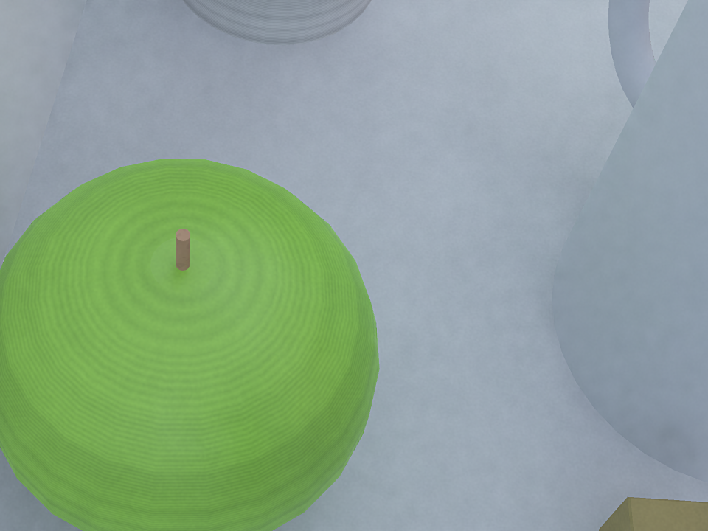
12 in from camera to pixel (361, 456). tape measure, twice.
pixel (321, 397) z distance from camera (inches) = 10
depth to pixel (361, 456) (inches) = 12
